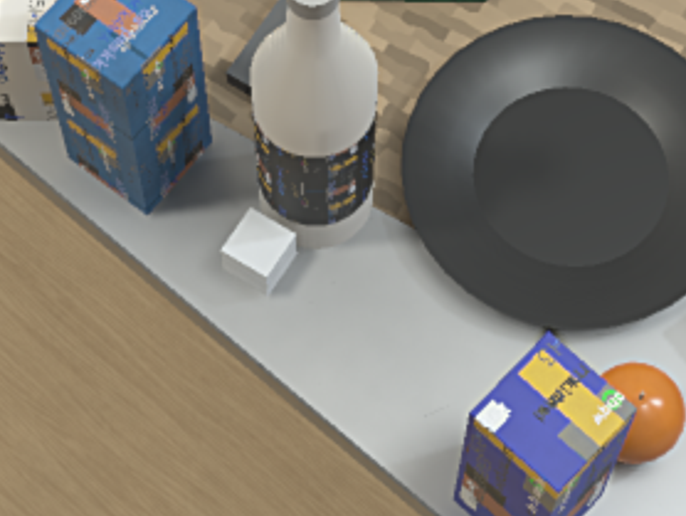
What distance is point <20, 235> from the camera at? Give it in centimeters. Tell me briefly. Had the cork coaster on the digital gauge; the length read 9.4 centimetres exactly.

215 centimetres.

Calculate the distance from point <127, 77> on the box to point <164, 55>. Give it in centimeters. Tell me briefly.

Somewhere around 3 centimetres.

